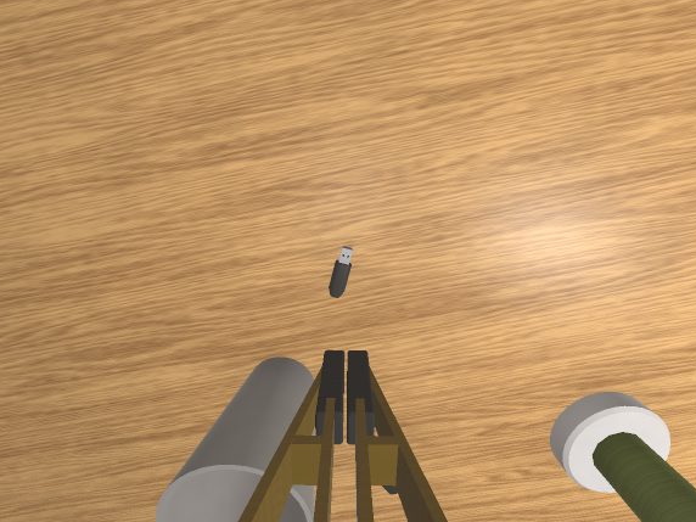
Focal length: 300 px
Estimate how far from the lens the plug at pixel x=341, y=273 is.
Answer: approximately 225mm
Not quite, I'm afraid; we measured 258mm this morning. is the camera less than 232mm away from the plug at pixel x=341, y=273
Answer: no
